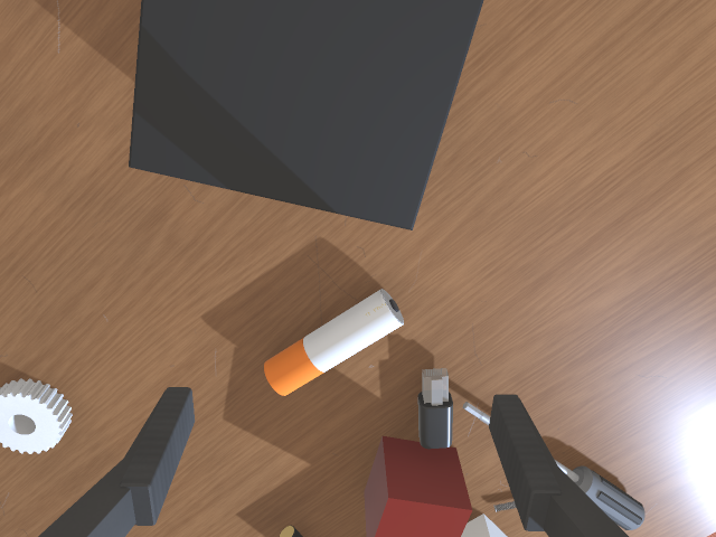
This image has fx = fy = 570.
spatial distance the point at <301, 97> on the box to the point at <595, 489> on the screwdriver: 25 centimetres.
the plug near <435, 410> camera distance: 27 centimetres.
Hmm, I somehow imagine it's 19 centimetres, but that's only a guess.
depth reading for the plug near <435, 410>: 27 centimetres.
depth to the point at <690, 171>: 23 centimetres.
